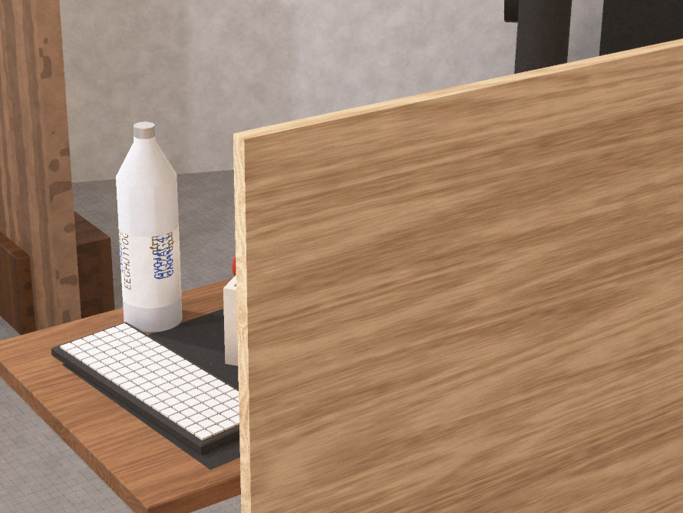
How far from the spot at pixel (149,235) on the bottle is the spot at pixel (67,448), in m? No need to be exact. 1.5 m.
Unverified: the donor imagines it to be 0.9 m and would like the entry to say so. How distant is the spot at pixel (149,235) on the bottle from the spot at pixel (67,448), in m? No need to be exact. 1.5 m.
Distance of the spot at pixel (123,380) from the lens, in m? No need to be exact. 2 m.
